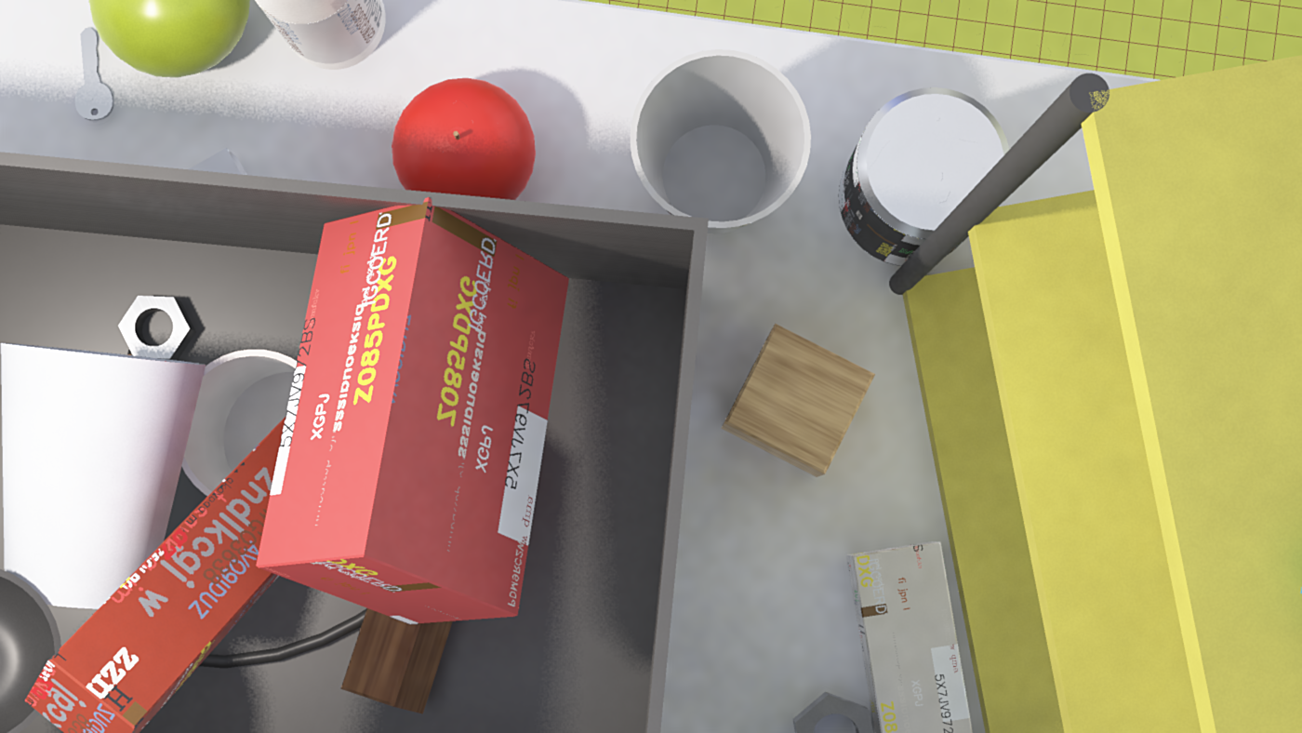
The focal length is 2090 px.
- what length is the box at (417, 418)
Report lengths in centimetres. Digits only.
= 17.6
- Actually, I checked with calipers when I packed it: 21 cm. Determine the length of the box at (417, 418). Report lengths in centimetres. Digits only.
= 21
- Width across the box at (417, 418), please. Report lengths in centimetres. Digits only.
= 13.4
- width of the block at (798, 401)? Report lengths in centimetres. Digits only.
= 6.8
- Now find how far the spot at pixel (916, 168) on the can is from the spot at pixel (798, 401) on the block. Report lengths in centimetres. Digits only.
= 15.8
